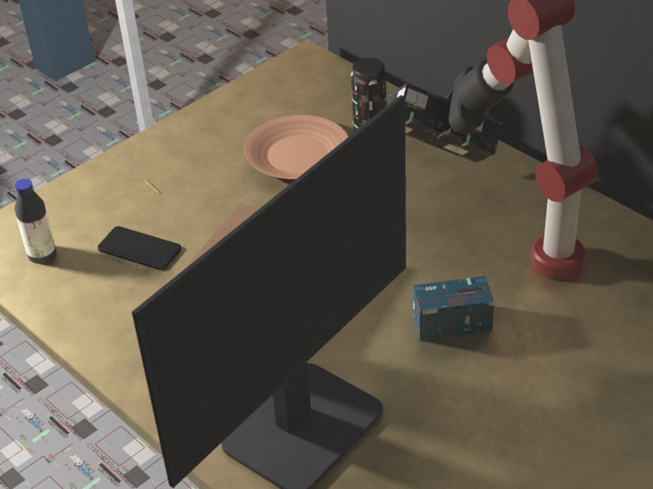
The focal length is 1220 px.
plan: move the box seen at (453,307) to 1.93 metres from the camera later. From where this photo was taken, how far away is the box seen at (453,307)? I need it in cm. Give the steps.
Real span ≈ 13.3 cm
Edges: (412, 313), (493, 302)
Apparent span = √((493 - 412)² + (313 - 302)²) = 82 px
Distance from the camera = focal length · real span / apparent span = 1220 · 13.3 / 82 = 197.9 cm
